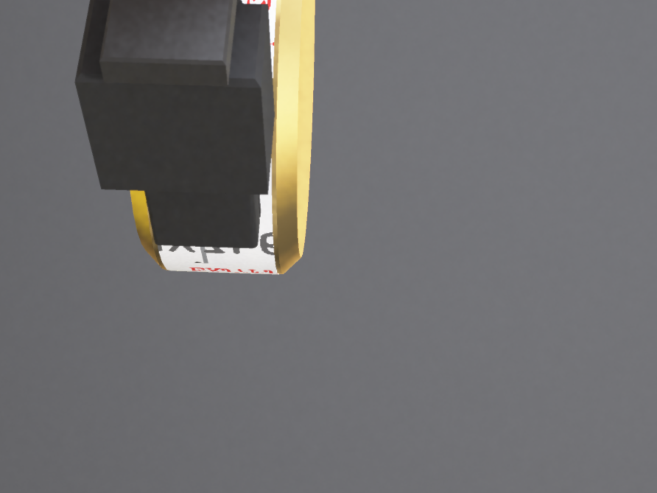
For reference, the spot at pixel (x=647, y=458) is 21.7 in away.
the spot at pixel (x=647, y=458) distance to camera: 21.7 in.
